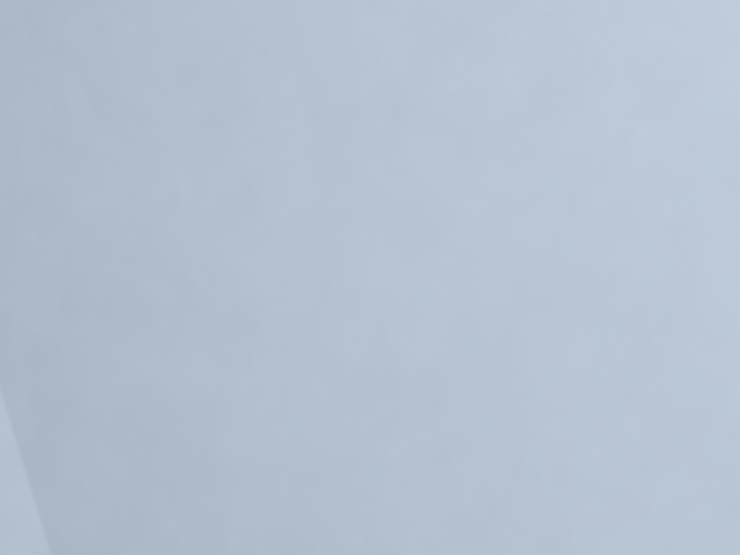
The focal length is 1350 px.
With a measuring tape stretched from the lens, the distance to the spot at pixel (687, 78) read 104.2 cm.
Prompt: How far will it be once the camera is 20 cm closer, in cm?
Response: 84.2

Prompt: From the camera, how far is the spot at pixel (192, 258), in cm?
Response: 126.1

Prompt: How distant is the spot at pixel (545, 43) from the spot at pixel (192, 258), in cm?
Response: 38.9

